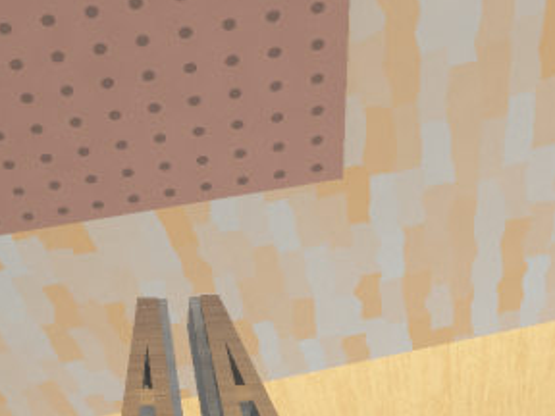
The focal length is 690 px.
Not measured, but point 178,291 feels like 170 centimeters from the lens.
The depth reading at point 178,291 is 61.8 centimeters.
